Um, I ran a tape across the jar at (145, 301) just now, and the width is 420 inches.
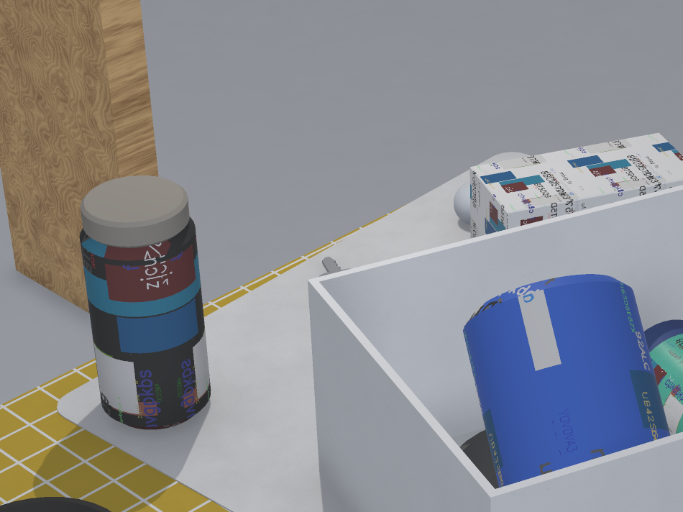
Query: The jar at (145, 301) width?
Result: About 2.3 inches, going by the photo. Is 420 inches a typo?
